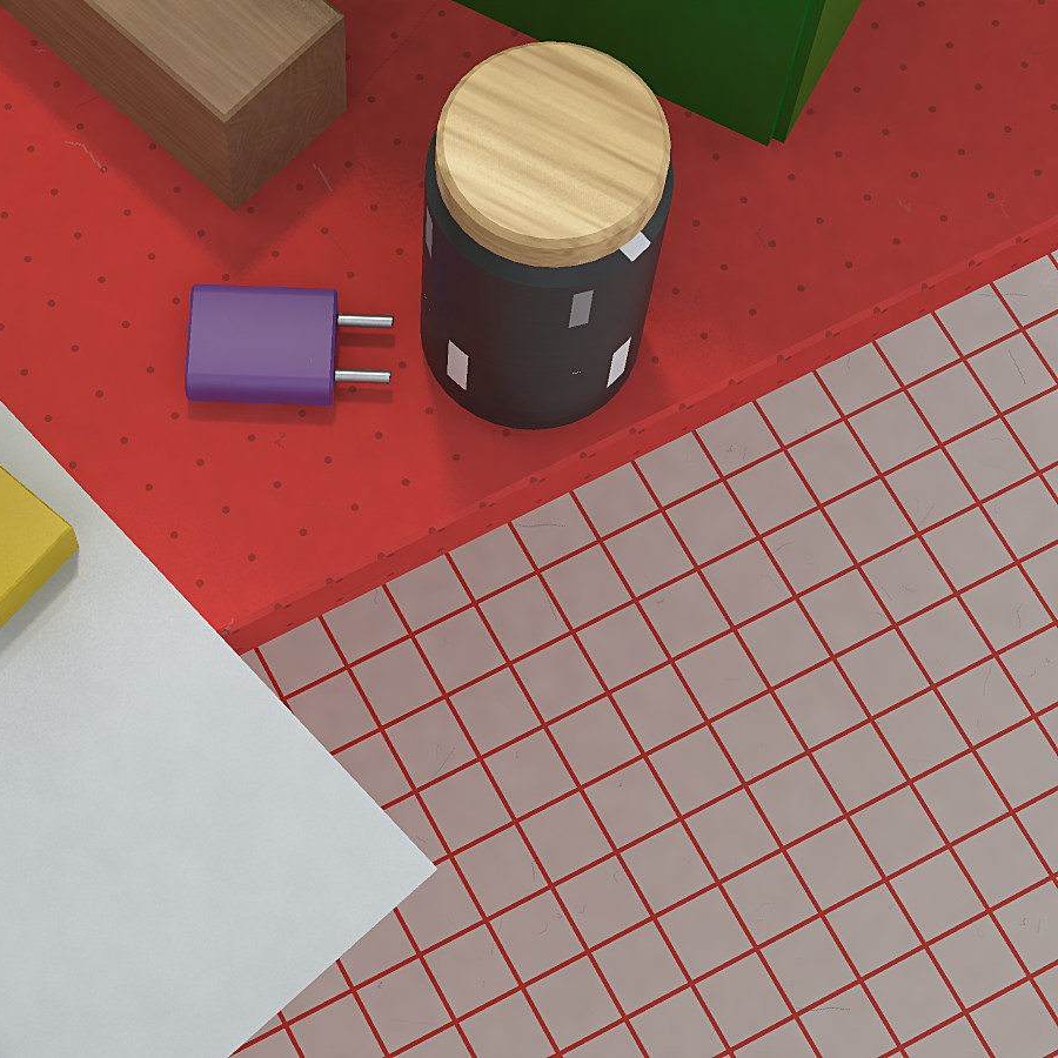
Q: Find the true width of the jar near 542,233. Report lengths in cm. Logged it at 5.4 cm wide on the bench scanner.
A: 5.4 cm, going by the figure you gave.
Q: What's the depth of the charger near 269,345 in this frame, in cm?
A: 66 cm.
